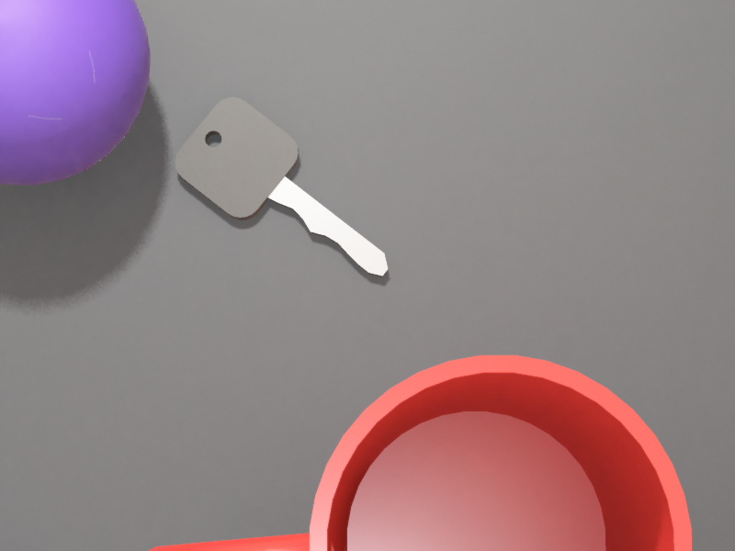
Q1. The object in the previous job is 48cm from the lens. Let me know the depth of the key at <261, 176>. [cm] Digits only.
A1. 39

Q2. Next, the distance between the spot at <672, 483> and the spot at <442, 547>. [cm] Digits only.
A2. 11

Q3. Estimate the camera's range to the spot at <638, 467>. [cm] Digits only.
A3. 30

